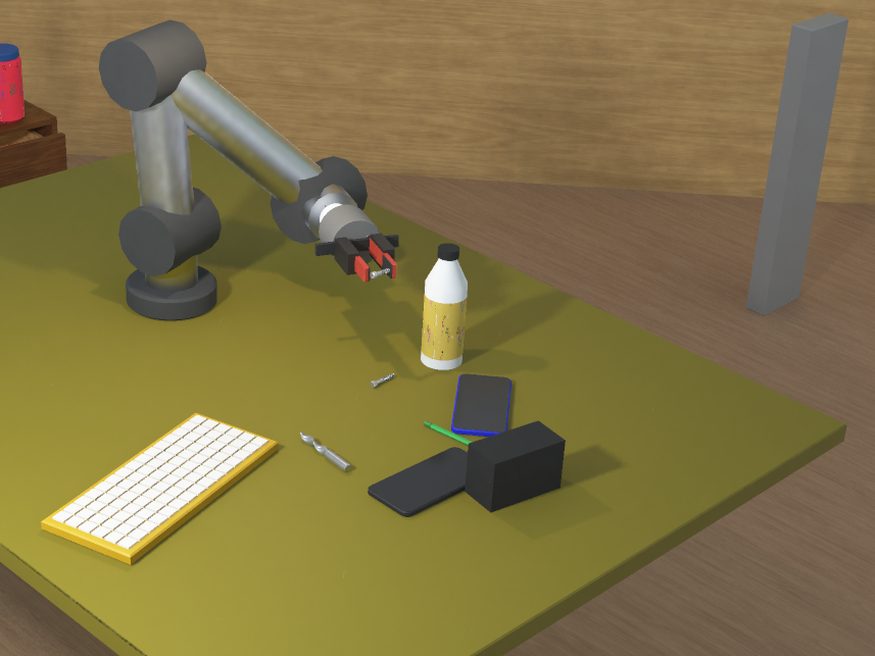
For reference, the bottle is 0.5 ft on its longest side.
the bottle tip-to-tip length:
0.5 ft.
